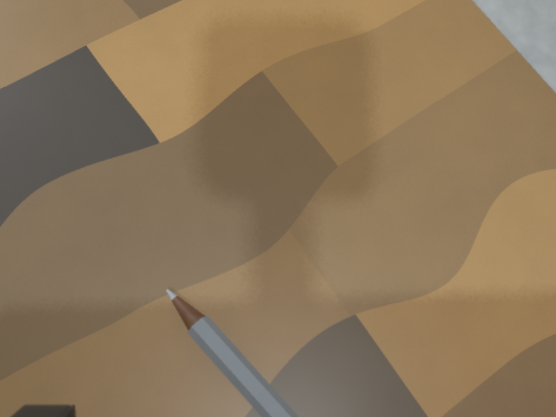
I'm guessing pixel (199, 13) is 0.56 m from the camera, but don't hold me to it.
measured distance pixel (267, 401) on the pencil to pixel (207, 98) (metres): 0.12
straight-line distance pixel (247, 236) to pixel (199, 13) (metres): 0.101
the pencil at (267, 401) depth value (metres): 0.212
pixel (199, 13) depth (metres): 0.277
